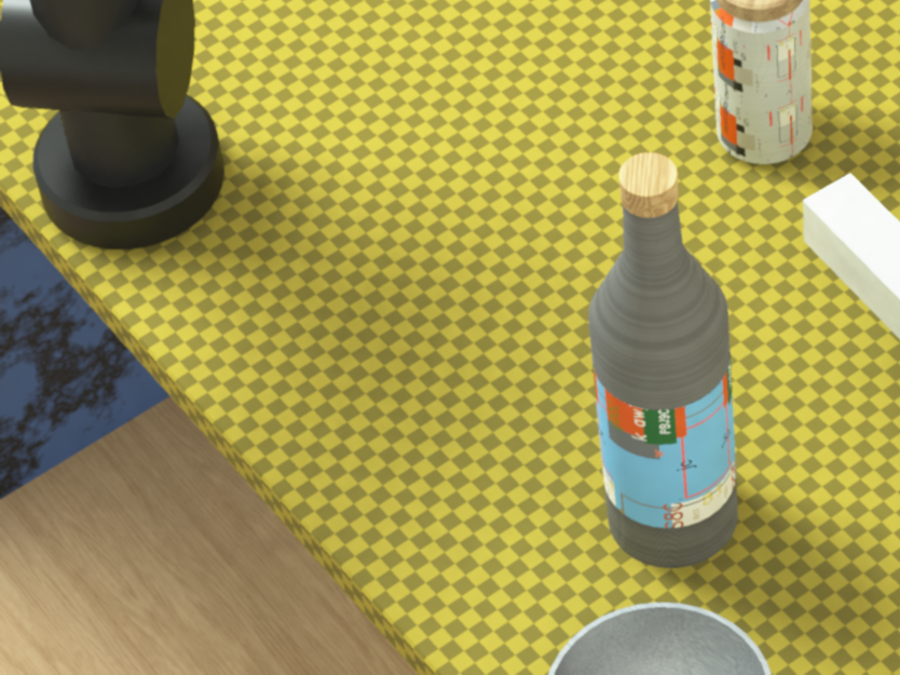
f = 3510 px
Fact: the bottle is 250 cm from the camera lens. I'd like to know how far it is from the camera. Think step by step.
Distance from the camera = 250.0 cm, as given
No estimate is needed, so the answer is 250.0 cm.
